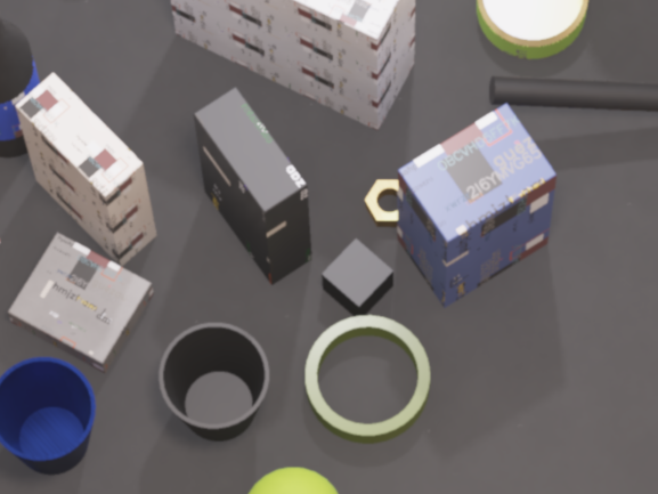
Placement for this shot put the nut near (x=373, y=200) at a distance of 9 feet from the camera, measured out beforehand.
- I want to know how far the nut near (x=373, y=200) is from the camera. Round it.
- 9 feet.
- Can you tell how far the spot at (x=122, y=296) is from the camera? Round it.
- 9 feet.
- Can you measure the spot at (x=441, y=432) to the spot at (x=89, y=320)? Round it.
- 1 foot.
